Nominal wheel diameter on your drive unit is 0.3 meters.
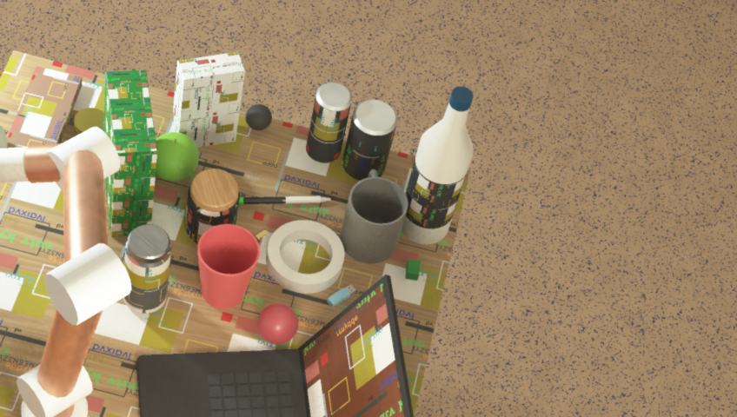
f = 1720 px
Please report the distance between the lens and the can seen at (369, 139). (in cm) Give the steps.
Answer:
Actual span: about 6.5 cm
Opposite edges: (347, 135), (391, 145)
Span in pixels = sqrt((391 - 347)^2 + (145 - 135)^2) = 45 px
Distance = focal length * actual span / span in pixels = 1720 * 6.5 / 45 = 248.4 cm
